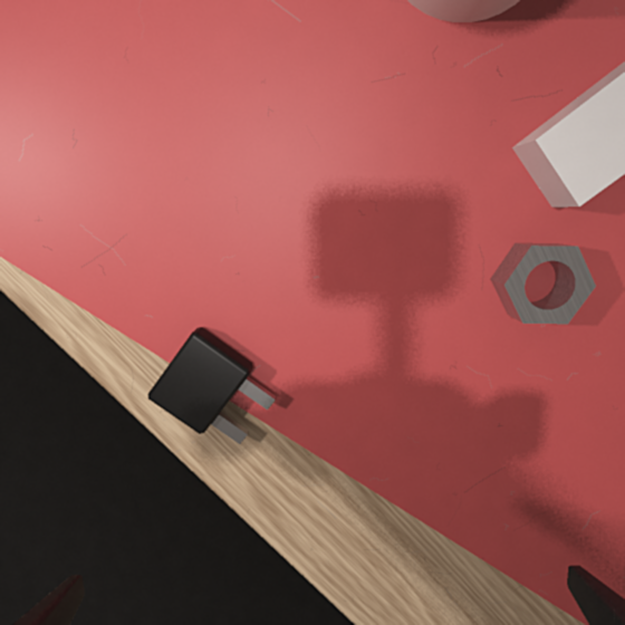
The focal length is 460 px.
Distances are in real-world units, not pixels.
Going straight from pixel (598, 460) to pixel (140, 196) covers 24.7 cm.
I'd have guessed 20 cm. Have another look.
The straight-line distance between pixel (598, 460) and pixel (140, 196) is 24.7 cm.
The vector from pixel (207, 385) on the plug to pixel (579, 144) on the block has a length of 17.8 cm.
